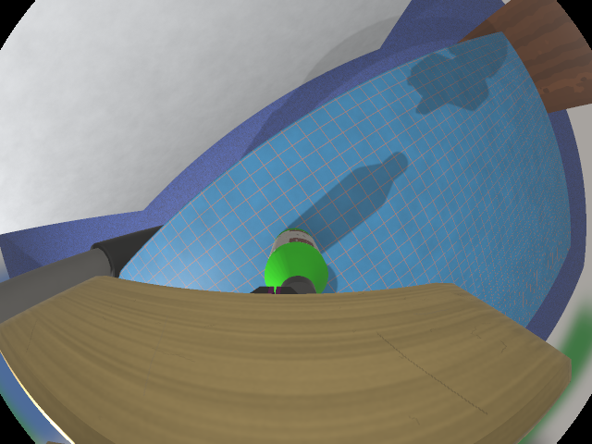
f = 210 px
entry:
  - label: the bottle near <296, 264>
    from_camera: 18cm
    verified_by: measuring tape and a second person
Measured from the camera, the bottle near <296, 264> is 18cm away.
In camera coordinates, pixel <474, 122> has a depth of 29cm.
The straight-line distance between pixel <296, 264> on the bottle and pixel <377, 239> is 18cm.
